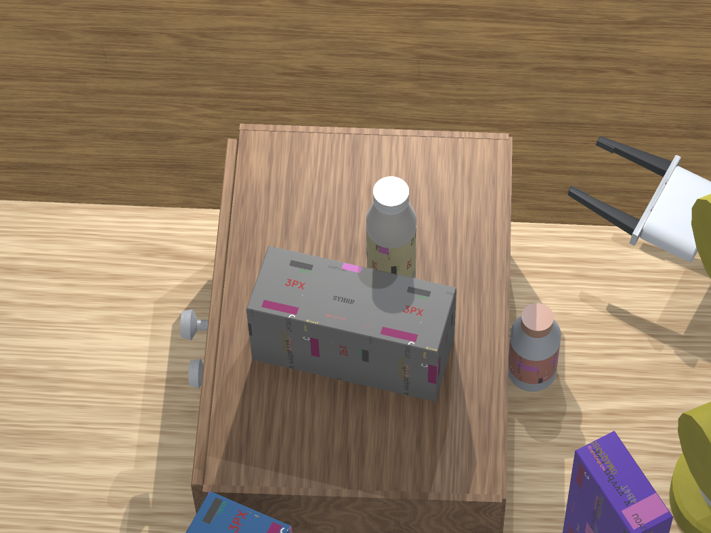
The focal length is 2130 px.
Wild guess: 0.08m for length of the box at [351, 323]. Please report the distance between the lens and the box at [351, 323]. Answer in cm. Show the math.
Real size ≈ 17.4 cm
Edge pixels: (250, 299), (452, 346)
Apparent size = √((452 - 250)² + (346 - 299)²) = 207 px
Distance from the camera = focal length × real size / apparent size = 2130 × 17.4 / 207 = 179.0 cm
